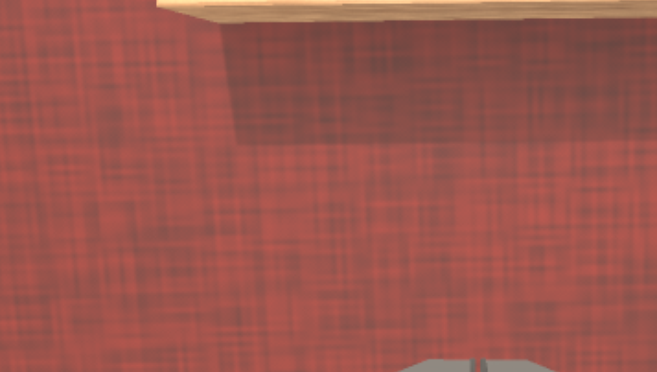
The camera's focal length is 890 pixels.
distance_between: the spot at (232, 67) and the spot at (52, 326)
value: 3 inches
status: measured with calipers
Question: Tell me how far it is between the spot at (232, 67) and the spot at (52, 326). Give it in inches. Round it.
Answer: 3 inches

